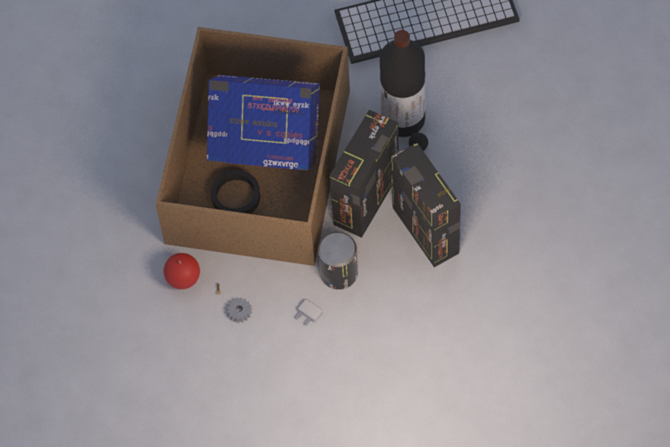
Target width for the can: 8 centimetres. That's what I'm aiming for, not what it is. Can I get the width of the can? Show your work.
Distance from the camera ≈ 448.9 cm
Edges: (319, 261), (357, 259)
Size in the image = √((357 - 319)² + (261 - 259)²) = 38 px
Focal length ≈ 2360 px
Physical size = distance from the camera × size in the image / focal length = 448.9 × 38 / 2360 = 7.2 cm
